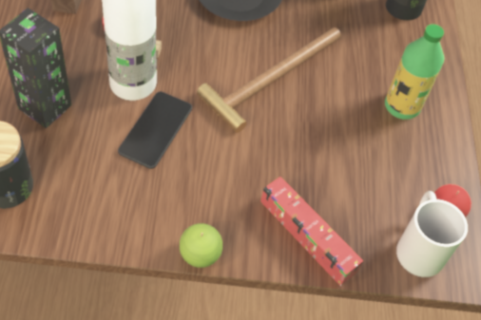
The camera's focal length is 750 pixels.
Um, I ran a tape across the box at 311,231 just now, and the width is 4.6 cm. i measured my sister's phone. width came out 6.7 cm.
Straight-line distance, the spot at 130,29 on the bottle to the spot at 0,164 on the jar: 26.5 cm.
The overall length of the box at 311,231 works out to 17 cm.
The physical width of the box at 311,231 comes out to 4.6 cm.
